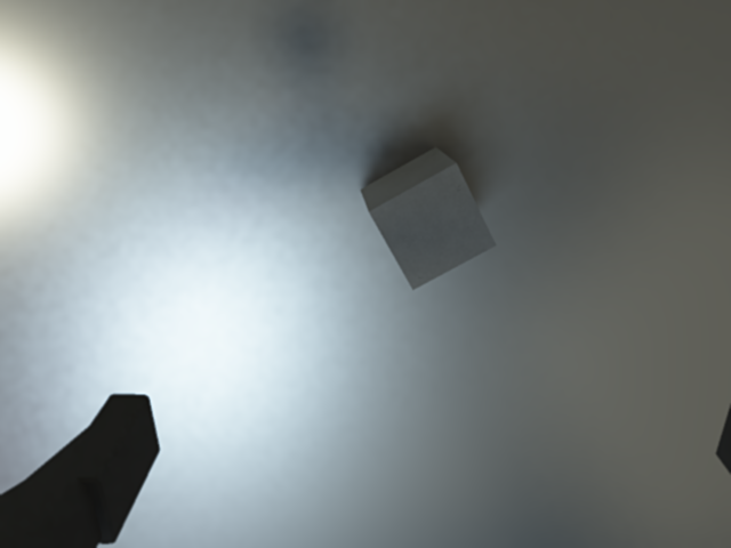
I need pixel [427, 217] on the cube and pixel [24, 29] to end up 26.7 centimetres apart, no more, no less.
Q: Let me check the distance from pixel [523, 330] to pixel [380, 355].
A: ~6.2 centimetres
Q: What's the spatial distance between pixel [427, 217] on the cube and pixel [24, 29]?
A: ~14.6 centimetres
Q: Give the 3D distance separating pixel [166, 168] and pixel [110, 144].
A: ~2 centimetres
